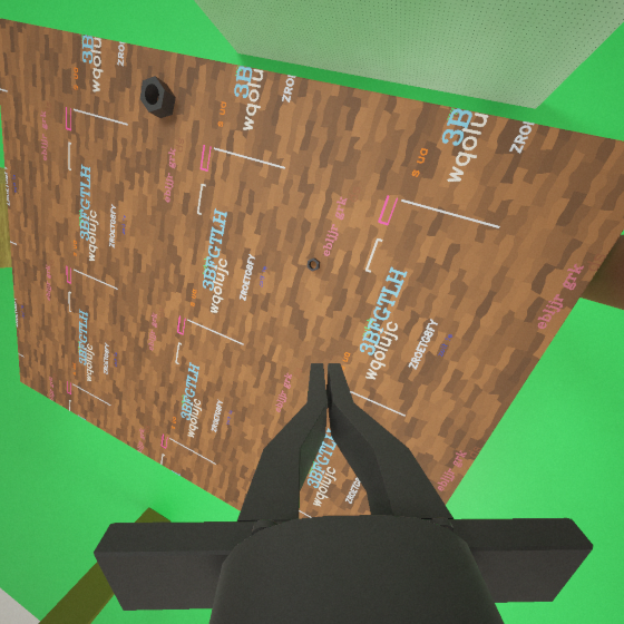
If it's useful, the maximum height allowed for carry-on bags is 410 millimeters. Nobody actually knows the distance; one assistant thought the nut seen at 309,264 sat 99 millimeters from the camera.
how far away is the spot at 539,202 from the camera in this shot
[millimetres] 288 millimeters
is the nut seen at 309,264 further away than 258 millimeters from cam yes
